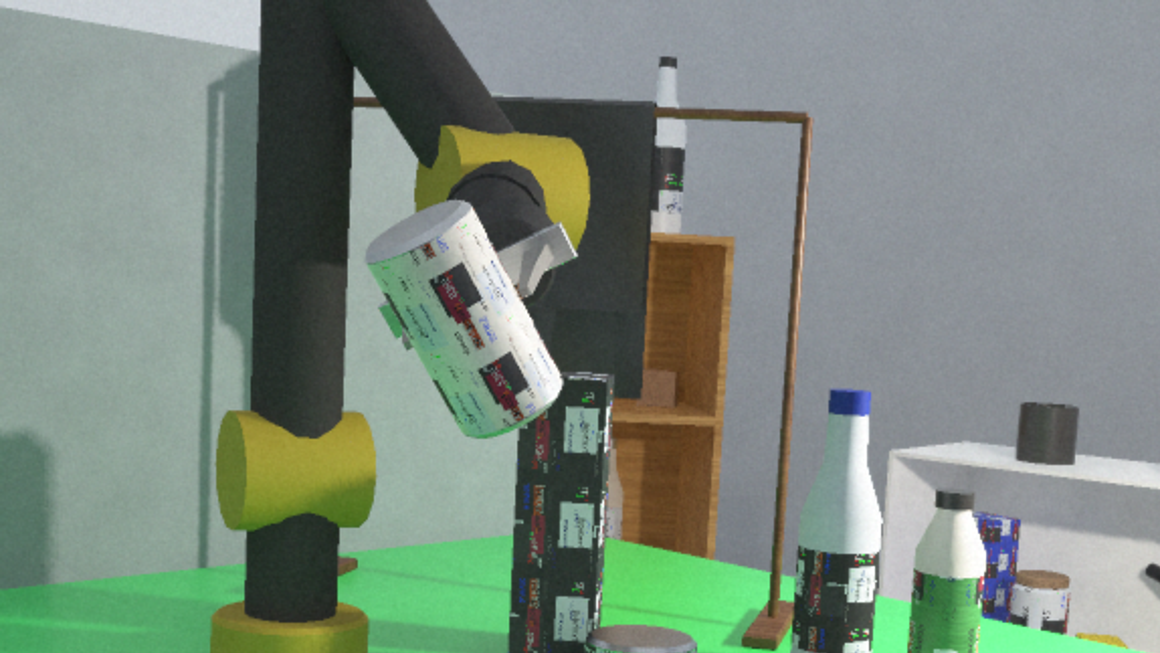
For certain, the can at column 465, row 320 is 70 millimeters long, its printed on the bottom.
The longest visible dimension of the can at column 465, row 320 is 70 millimeters.
